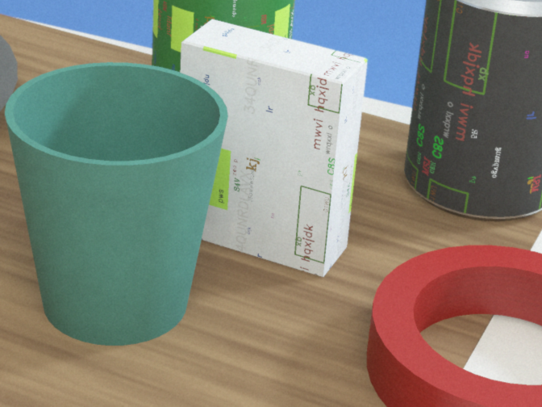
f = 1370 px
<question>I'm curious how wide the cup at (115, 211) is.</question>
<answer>I'd estimate 7.2 centimeters.</answer>
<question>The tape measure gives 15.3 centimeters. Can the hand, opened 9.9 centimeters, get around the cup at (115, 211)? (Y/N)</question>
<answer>N.</answer>
